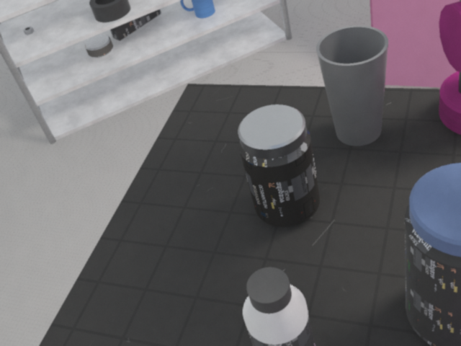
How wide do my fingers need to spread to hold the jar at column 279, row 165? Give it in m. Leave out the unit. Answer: 0.062
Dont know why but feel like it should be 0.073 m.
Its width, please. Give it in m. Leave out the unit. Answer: 0.062
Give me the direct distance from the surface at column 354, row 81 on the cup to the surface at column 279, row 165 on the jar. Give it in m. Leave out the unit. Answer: 0.123
